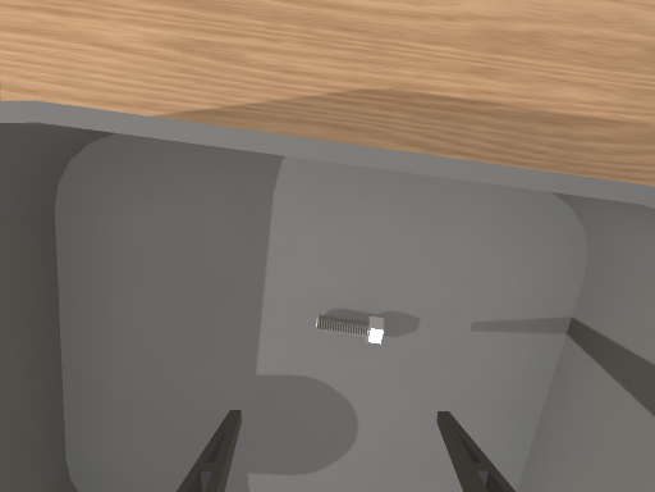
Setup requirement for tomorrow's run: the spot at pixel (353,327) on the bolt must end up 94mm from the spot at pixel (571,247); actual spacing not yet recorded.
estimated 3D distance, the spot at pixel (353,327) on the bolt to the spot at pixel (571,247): 114mm
